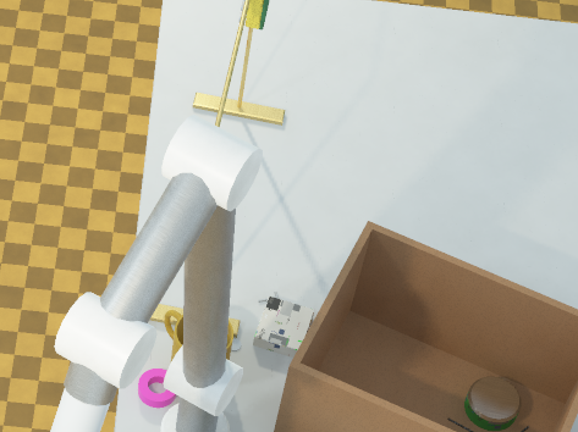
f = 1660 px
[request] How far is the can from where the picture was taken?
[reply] roughly 2.6 m
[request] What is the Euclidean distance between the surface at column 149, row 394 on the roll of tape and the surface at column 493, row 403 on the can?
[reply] roughly 0.54 m
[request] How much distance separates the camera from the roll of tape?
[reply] roughly 2.57 m
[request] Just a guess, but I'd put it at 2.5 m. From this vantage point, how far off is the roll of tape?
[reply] roughly 2.57 m
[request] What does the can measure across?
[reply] roughly 0.08 m
